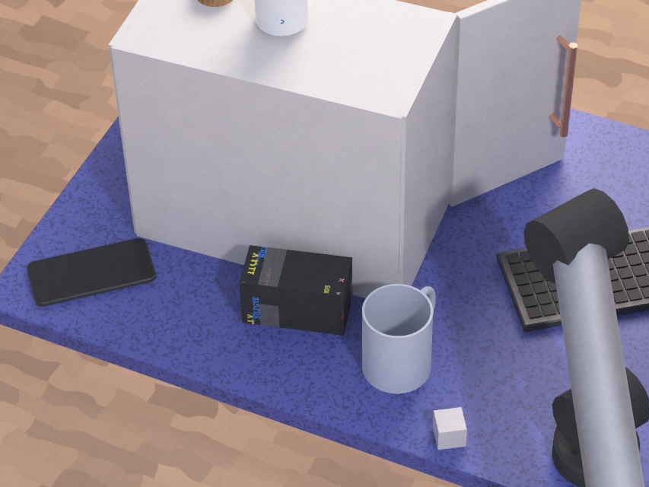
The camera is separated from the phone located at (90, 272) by 2.4 metres.
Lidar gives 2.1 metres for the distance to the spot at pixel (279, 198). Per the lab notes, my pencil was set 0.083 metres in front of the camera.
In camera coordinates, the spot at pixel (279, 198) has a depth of 2.1 metres.
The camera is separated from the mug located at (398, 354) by 2 metres.
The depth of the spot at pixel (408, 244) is 2.1 metres.
